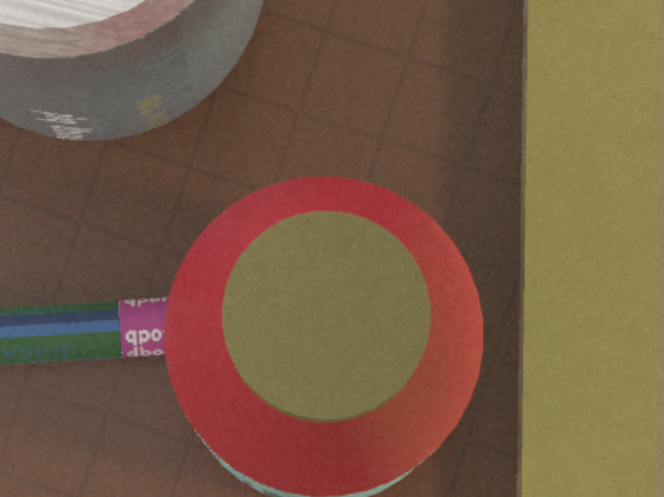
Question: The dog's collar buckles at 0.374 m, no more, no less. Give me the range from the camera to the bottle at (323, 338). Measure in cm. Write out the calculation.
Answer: Actual size ≈ 5.0 cm
Opposite edges: (202, 439), (444, 232)
Apparent size = √((444 - 202)² + (439 - 232)²) = 318 px
Focal length ≈ 3710 px
Depth = focal length · actual size / apparent size = 3710 · 5.0 / 318 = 58.3 cm
